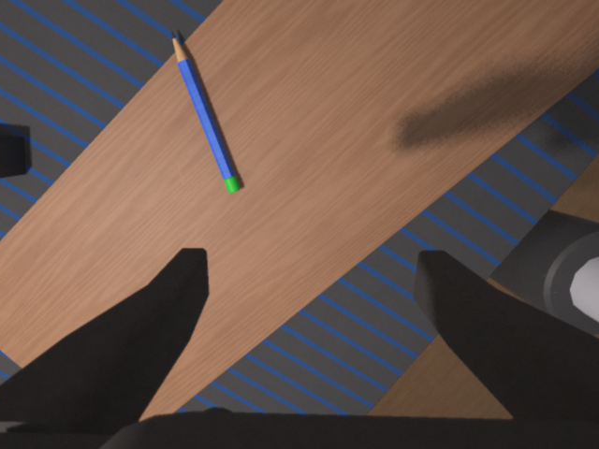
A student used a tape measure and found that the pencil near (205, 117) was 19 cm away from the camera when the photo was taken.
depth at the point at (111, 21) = 18 cm.
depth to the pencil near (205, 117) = 19 cm.
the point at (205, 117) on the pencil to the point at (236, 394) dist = 18 cm.
